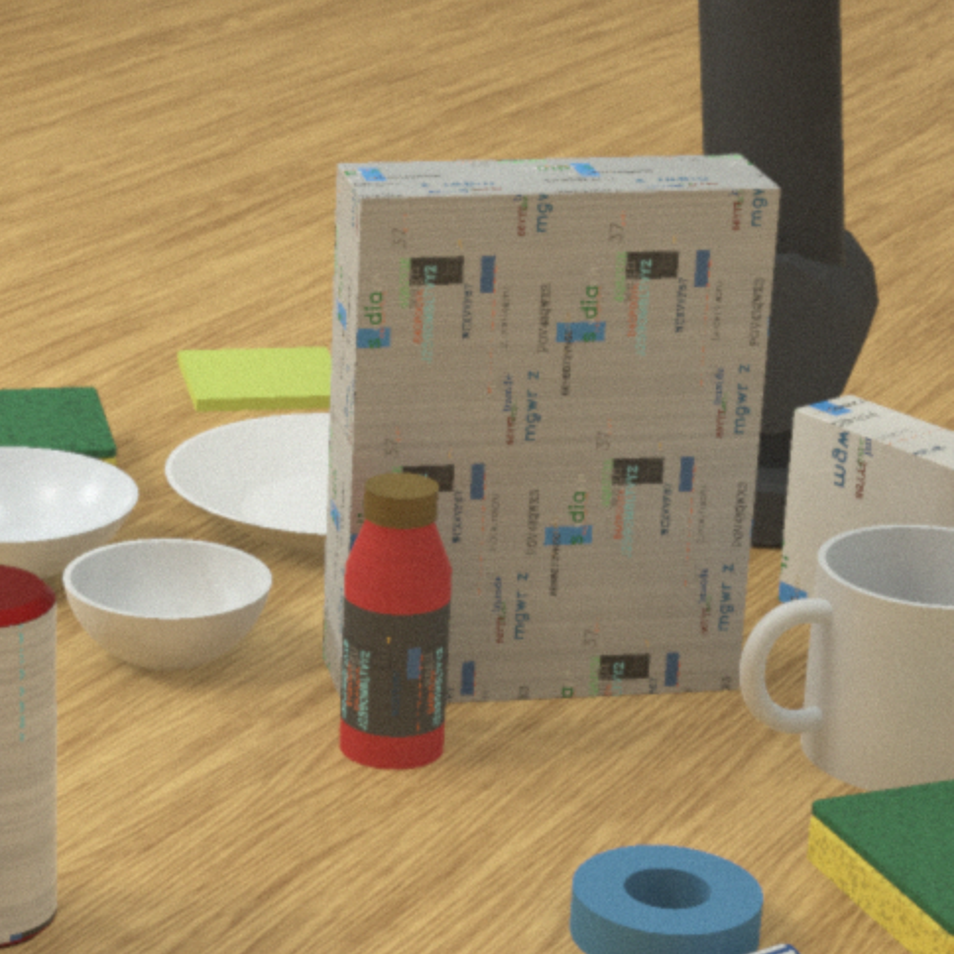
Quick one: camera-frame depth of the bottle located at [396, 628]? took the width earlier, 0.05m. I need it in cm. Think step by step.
True size ~ 5.0 cm (from the question)
Edge pixels: (342, 619), (449, 623)
Size in the image = sqrt((449 - 342)**2 + (623 - 619)**2) = 107 px
Focal length ~ 3020 px
Depth = focal length * true size / size in the image = 3020 * 5.0 / 107 = 141.1 cm
